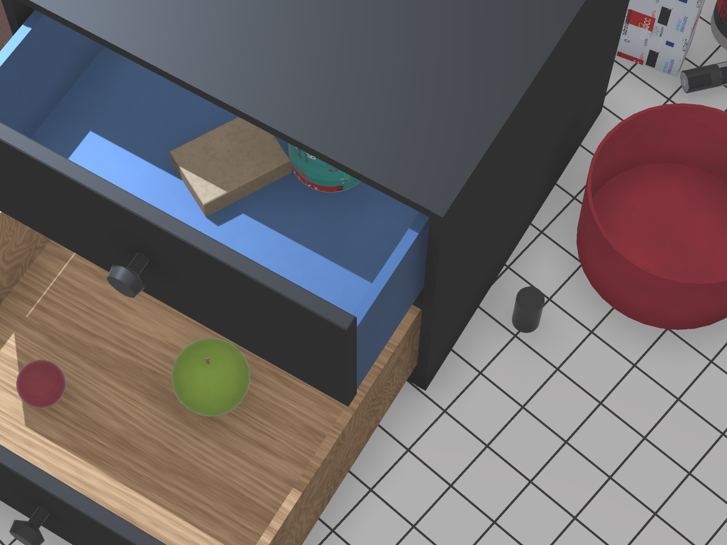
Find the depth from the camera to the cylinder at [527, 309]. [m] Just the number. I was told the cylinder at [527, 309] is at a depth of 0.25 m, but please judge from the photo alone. 1.361
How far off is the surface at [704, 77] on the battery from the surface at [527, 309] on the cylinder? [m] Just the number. 0.299
